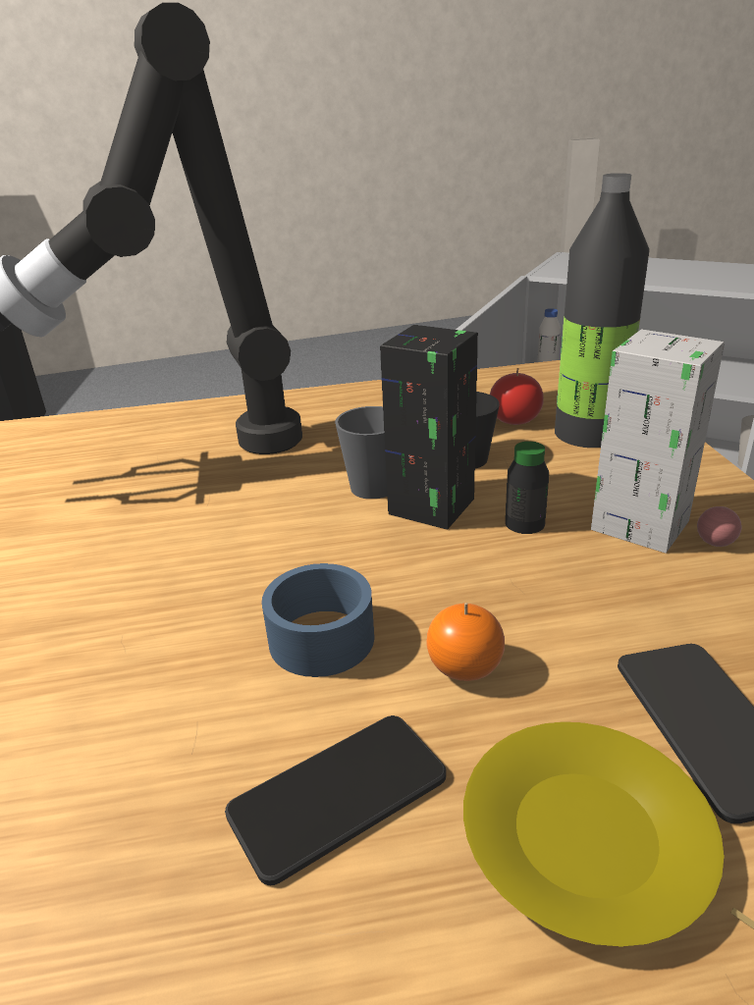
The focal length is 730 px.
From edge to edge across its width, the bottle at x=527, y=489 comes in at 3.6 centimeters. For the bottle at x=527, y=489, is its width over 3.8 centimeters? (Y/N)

N

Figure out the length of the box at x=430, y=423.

18.4 centimeters

